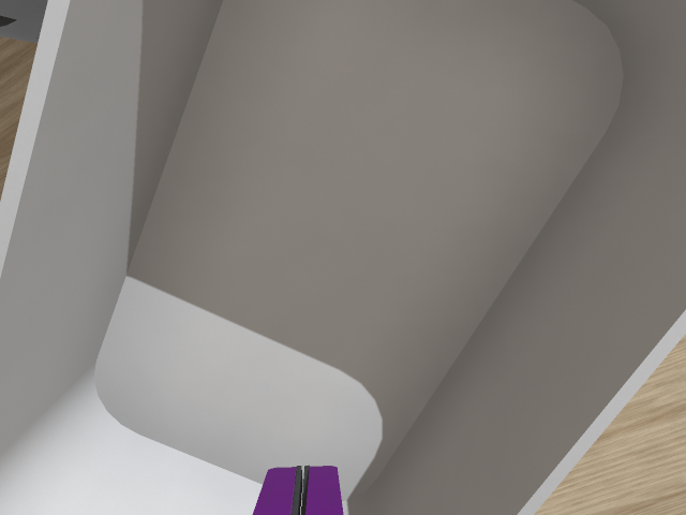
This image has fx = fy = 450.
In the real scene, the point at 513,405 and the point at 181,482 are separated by 14.6 centimeters, point to point.
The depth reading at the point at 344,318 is 18.7 centimeters.
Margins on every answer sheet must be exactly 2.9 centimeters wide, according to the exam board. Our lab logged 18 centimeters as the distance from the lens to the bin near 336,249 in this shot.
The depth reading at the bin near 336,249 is 18 centimeters.
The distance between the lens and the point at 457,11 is 15.2 centimeters.
